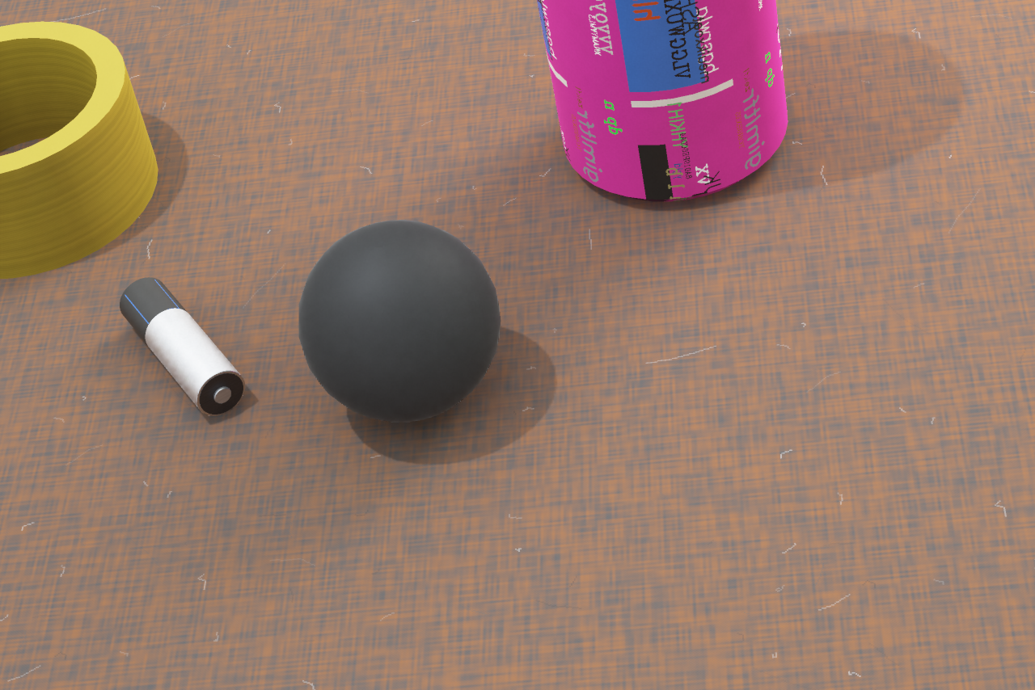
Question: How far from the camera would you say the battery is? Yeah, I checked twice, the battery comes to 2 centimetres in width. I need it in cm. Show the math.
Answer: Real size ~ 2.0 cm (from the question)
Edges: (162, 362), (202, 329)
Size in the image = sqrt((202 - 162)**2 + (362 - 329)**2) = 52 px
Focal length ~ 2370 px
Distance = focal length * real size / size in the image = 2370 * 2.0 / 52 = 91.2 cm
